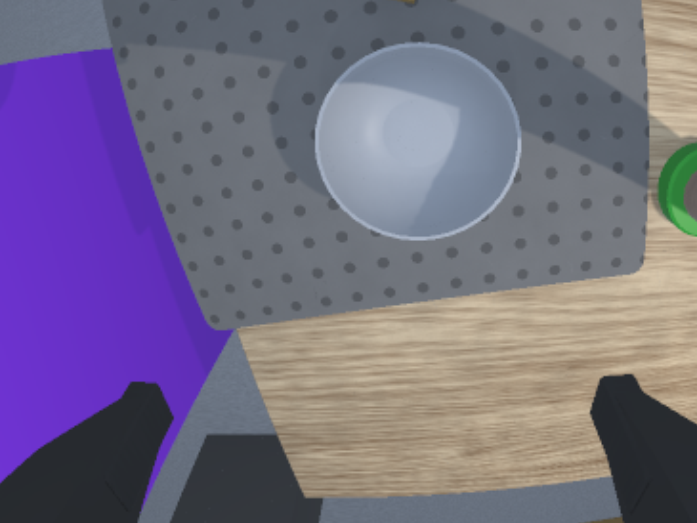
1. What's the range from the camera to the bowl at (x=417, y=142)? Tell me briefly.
The bowl at (x=417, y=142) sits 368 mm from the camera.
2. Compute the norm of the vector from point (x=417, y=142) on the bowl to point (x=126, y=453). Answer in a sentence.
The 3D distance between point (x=417, y=142) on the bowl and point (x=126, y=453) comes to 333 mm.
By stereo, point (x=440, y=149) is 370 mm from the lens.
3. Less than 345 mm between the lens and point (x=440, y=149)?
no
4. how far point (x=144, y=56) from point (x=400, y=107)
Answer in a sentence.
Measured point to point, point (x=144, y=56) and point (x=400, y=107) are 240 mm apart.
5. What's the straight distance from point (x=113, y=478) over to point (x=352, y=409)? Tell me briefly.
From point (x=113, y=478) to point (x=352, y=409) it is 462 mm.
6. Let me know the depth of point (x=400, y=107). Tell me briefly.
The depth of point (x=400, y=107) is 360 mm.
